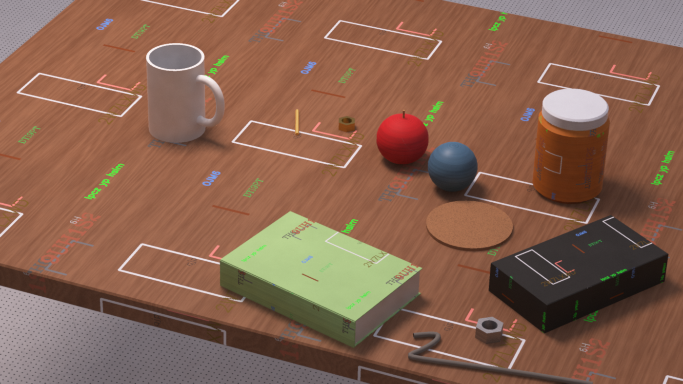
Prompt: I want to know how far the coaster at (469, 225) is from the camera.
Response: 2.07 meters, roughly.

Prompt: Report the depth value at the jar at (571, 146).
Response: Close to 2.07 meters.

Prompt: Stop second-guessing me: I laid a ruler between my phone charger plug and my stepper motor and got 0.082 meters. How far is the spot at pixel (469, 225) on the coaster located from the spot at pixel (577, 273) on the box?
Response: It comes to 0.17 meters.

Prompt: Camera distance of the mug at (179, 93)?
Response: The mug at (179, 93) sits about 2.18 meters away.

